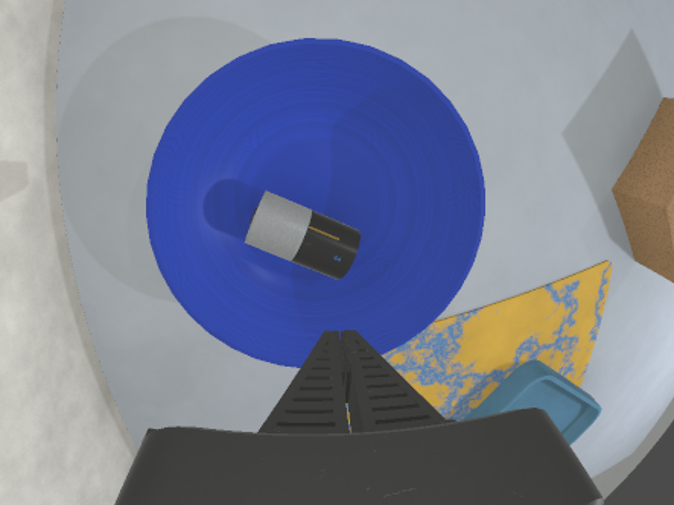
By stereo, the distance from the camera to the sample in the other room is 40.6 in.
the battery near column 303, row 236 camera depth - 7 in
